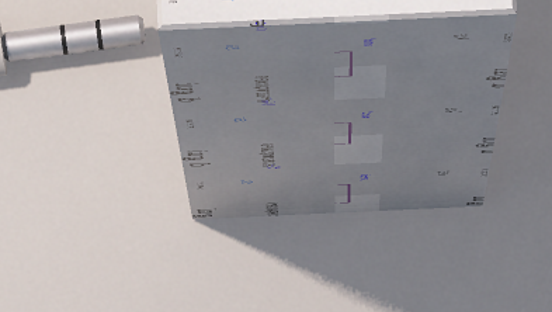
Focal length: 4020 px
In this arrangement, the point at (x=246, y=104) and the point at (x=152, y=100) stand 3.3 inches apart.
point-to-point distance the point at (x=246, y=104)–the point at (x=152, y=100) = 3.3 inches
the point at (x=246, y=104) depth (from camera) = 21.9 inches
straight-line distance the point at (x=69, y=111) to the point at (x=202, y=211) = 1.1 inches
